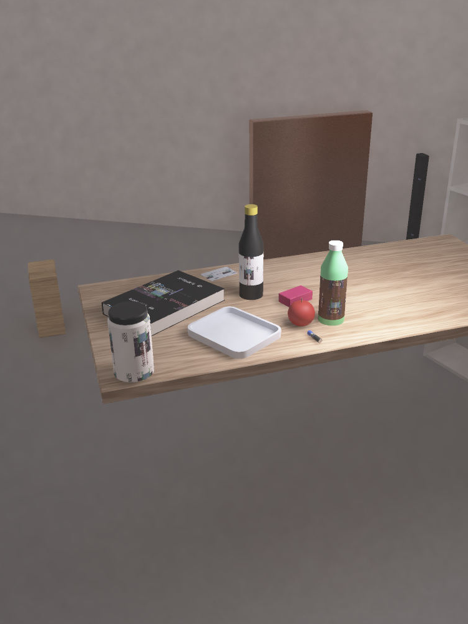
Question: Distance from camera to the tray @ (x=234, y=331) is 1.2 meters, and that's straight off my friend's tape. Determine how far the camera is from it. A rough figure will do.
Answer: 1.2 meters

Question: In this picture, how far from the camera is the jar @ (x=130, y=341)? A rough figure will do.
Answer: 1 meter

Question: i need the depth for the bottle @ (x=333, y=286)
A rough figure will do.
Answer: 1.2 meters

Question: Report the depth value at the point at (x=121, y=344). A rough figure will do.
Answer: 1 meter

